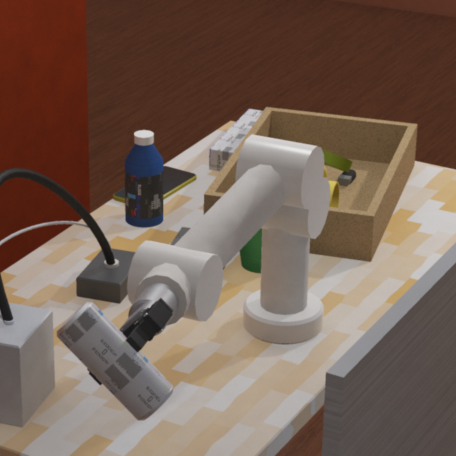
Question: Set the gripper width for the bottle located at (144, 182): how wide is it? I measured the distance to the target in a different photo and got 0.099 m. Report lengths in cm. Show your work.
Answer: Depth ≈ 252.0 cm
Edge pixels: (125, 178), (163, 178)
Size in pixels = 163 - 125 = 38 px
Focal length ≈ 1640 px
True size = depth × size in pixels / focal length = 252.0 × 38 / 1640 = 5.8 cm
